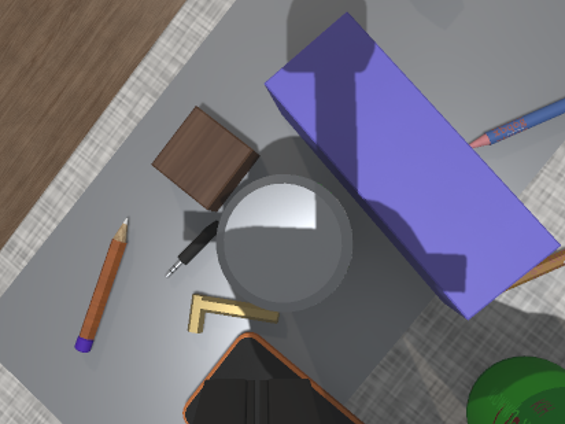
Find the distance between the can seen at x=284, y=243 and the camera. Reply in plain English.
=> About 21.8 cm.
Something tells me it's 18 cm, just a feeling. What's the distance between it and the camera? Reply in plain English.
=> About 21.8 cm.
